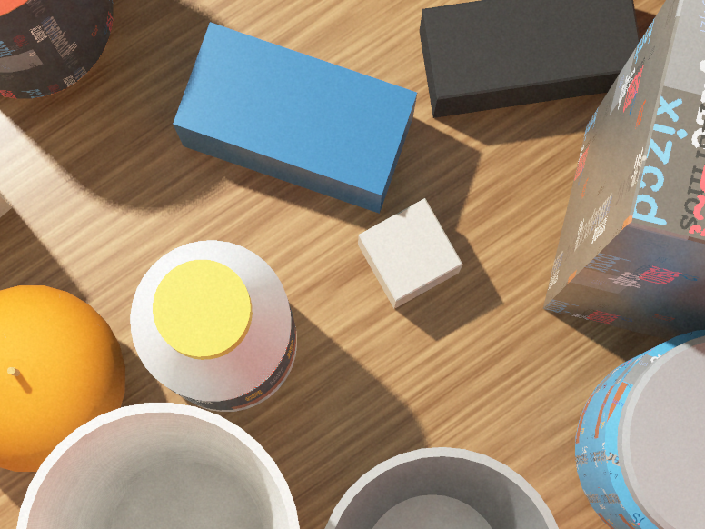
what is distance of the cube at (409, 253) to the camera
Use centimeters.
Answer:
67.6
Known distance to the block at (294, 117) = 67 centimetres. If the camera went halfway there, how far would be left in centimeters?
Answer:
33.5
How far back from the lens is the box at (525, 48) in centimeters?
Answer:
68.2
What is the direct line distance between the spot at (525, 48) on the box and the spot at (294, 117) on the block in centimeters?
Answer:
8.8
